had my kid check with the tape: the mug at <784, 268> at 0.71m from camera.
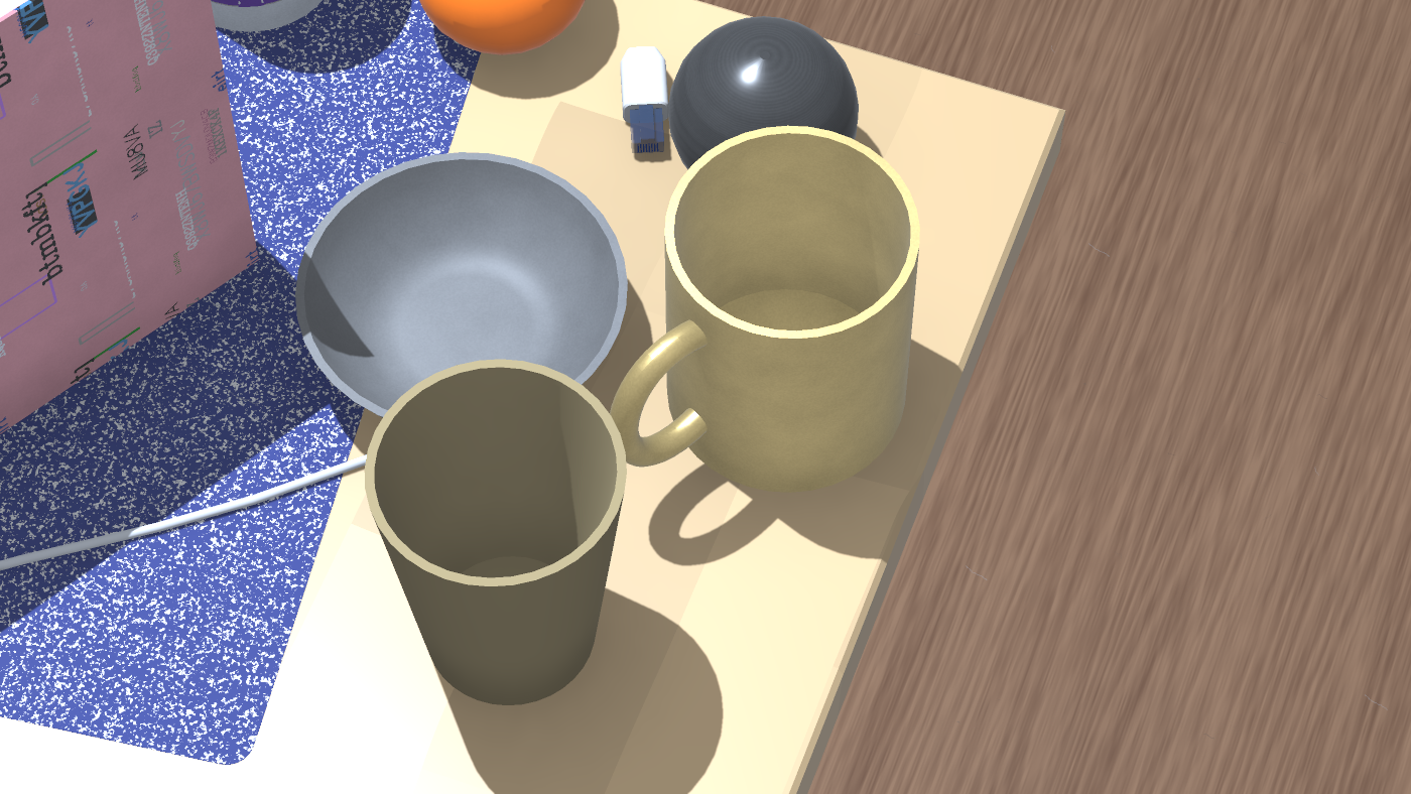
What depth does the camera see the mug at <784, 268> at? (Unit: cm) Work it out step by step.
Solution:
Depth = 71.0 cm (given)
So the depth is 71.0 cm.
